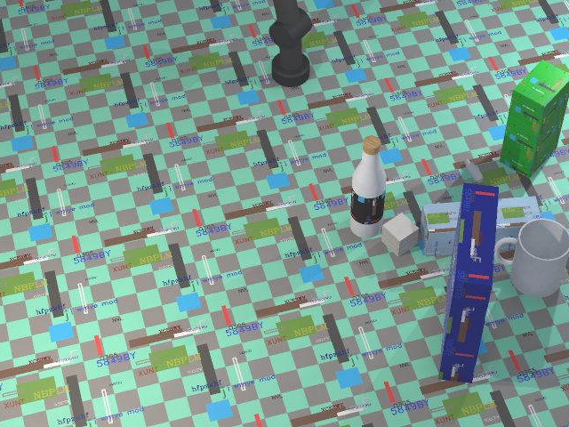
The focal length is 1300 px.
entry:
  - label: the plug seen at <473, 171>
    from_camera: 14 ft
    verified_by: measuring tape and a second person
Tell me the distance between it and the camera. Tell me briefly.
The depth of the plug seen at <473, 171> is 14 ft.
